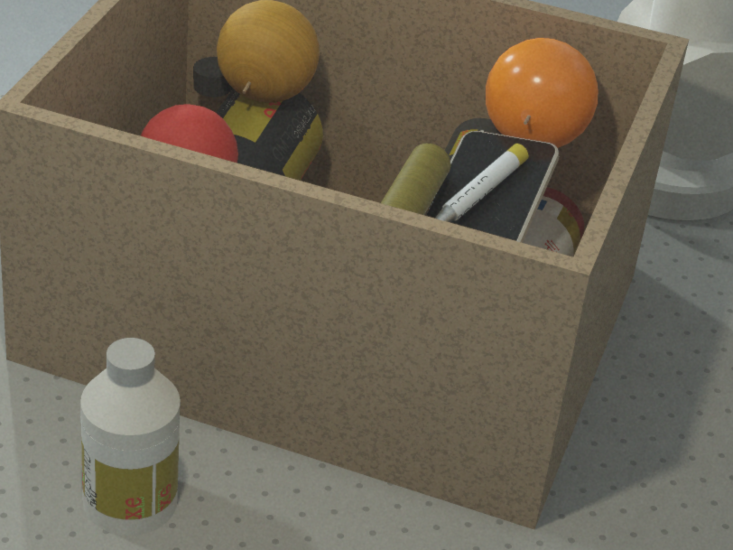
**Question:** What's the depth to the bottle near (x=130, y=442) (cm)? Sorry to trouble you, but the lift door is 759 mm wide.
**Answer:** Around 108.9 centimetres

